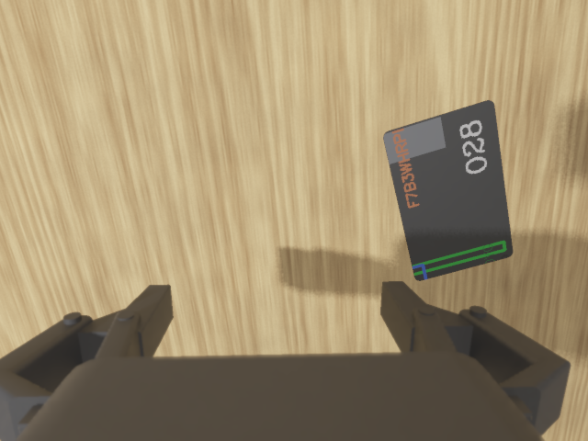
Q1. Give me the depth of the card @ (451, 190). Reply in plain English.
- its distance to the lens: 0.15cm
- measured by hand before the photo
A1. It looks closer to 20cm, so I'd double-check that 0.15cm.

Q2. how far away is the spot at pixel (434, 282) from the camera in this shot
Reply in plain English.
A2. Its depth is about 21.8cm.

